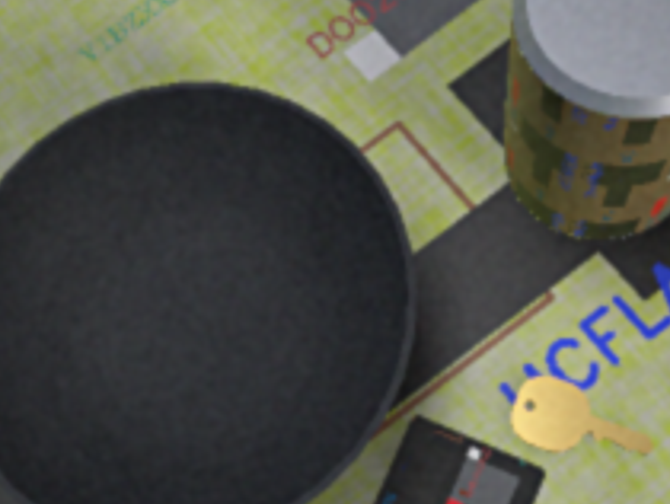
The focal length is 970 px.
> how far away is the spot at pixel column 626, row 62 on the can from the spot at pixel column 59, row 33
Around 27.1 cm.
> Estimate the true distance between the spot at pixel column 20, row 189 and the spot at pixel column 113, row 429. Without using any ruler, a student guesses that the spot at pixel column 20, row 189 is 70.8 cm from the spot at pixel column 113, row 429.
Around 9.9 cm.
